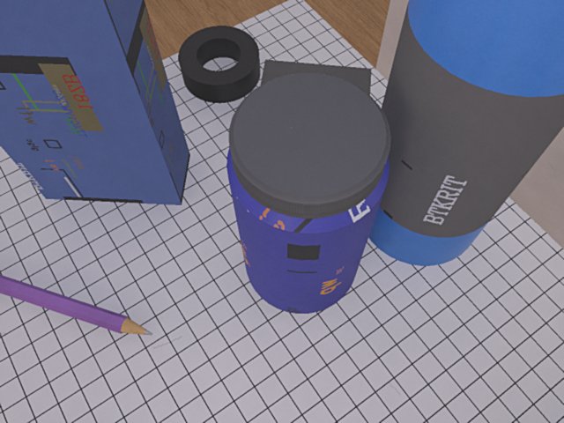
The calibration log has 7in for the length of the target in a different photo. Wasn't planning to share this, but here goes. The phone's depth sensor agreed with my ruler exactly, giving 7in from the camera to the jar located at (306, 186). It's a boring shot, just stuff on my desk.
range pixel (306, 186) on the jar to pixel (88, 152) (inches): 6
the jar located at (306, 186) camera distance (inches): 7
